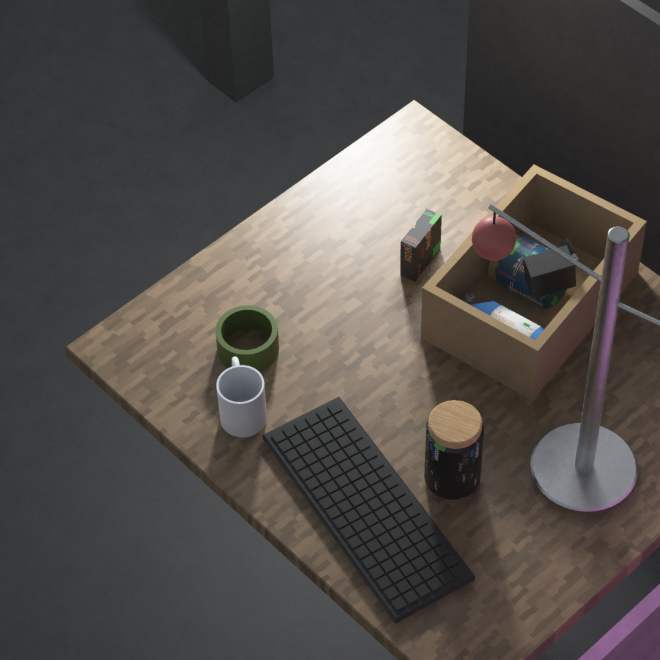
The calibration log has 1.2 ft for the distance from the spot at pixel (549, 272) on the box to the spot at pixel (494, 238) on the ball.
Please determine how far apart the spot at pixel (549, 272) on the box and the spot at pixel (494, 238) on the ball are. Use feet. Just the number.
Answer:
1.2
